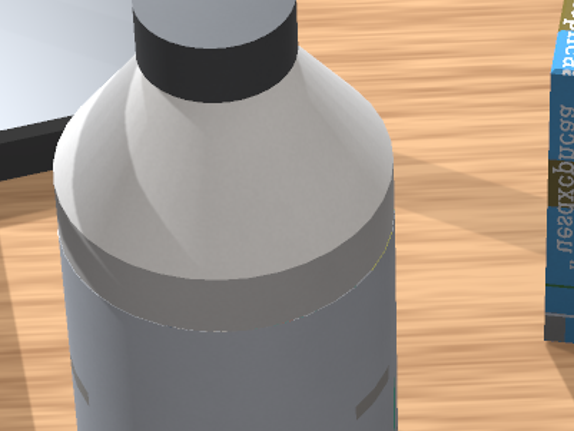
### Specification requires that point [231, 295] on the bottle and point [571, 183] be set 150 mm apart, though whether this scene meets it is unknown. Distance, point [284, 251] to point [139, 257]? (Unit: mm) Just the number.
27

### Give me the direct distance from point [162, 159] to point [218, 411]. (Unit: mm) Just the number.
54

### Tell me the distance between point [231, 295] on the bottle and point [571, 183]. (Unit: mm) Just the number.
109

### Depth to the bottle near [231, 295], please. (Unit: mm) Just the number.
695

